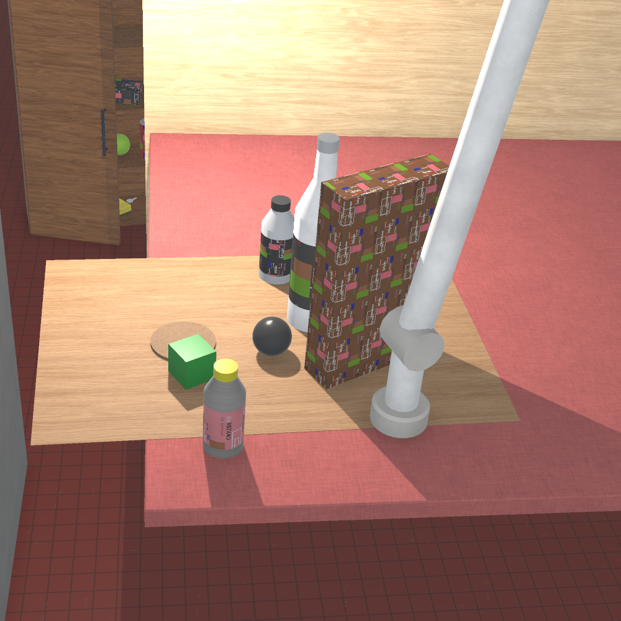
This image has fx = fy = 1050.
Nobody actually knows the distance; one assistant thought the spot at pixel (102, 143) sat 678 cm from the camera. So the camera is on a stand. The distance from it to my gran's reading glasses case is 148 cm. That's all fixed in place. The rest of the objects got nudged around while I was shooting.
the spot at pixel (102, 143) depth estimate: 316 cm
